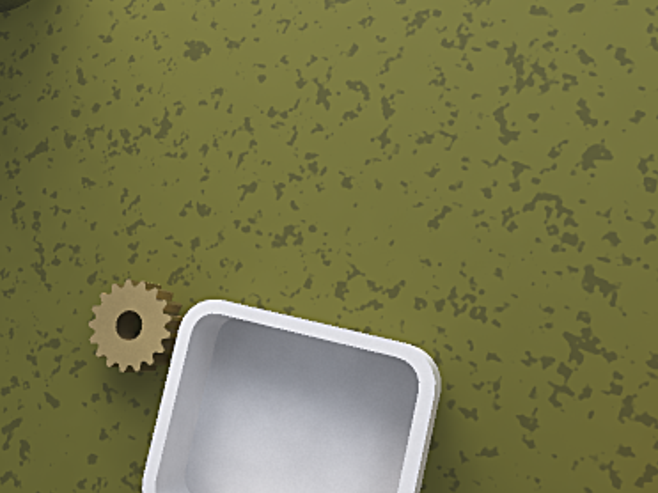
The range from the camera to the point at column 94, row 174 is 31 cm.
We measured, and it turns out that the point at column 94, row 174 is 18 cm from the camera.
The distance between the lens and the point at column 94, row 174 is 18 cm.
